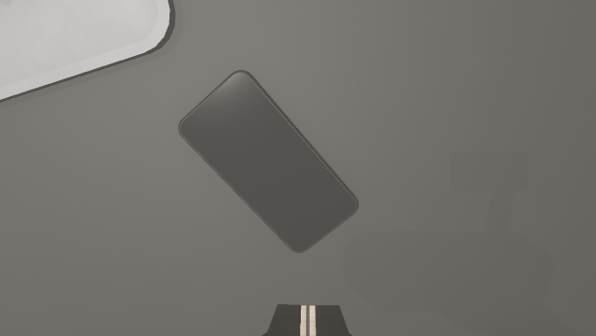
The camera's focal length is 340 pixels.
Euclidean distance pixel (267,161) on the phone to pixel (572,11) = 25 cm
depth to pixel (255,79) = 25 cm
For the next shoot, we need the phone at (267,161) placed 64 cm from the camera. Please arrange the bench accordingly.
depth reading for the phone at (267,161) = 26 cm
